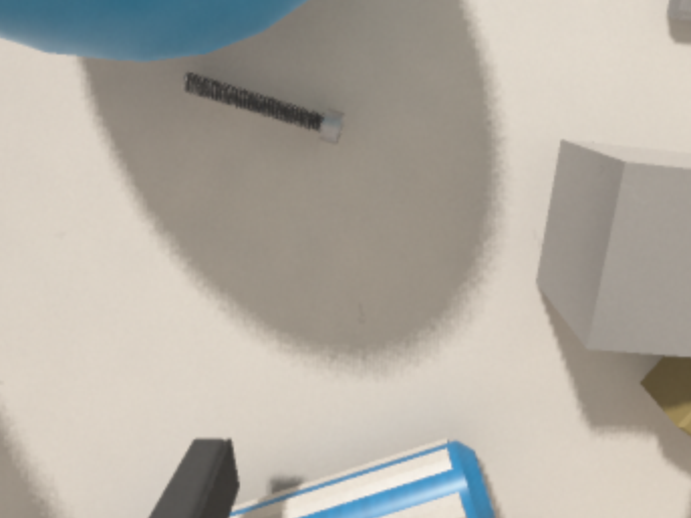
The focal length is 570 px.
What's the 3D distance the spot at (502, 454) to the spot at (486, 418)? 1 centimeter
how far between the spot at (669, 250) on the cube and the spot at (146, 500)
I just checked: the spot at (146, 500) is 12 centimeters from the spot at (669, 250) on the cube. 12 centimeters
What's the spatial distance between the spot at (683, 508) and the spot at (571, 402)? 4 centimeters
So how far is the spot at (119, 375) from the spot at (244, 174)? 5 centimeters
